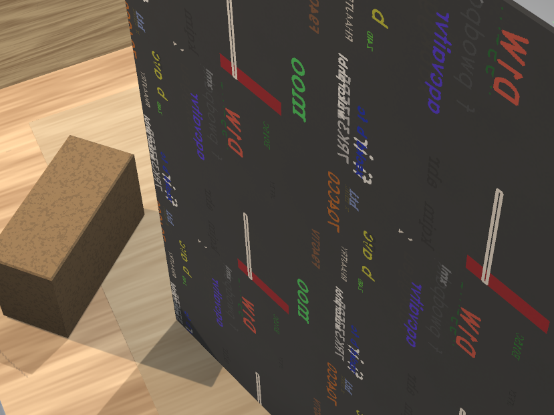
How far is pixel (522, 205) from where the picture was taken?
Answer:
31.6 centimetres
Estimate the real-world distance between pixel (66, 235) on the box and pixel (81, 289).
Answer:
3.1 centimetres
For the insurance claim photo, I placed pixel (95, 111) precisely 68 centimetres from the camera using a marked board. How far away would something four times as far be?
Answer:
272 centimetres
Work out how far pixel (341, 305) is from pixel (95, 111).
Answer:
28.6 centimetres
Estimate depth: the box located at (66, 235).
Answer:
56.6 centimetres
